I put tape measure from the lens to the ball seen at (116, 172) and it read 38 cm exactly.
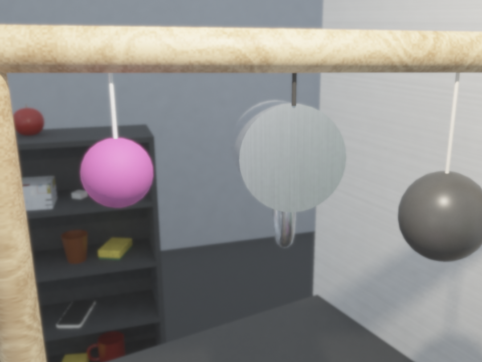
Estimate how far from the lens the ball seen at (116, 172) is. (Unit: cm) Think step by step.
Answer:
Depth = 38.0 cm (given)
Answer: 38.0 cm
